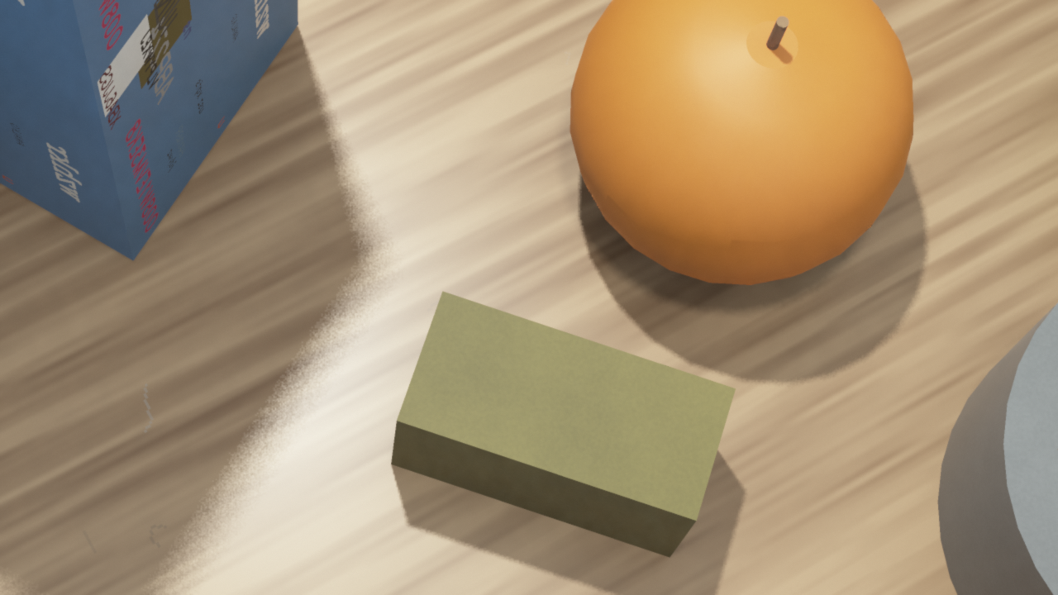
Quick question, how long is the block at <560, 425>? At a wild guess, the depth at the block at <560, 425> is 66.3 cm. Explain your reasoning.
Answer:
Depth ≈ 43.3 cm
Endpoints: (413, 376), (709, 475)
Apparent span = √((709 − 413)² + (475 − 376)²) = 312 px
Focal length ≈ 2140 px
Actual span = depth × apparent span / focal length = 43.3 × 312 / 2140 = 6.3 cm
